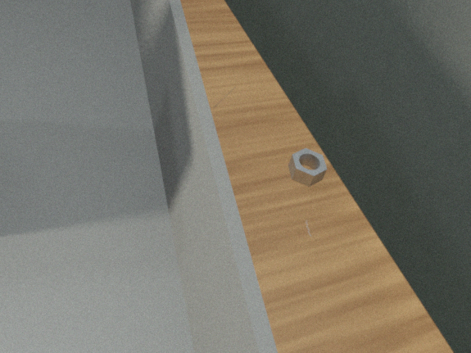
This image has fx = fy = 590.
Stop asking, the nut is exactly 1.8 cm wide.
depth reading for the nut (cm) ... 29.5
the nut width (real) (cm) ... 1.8
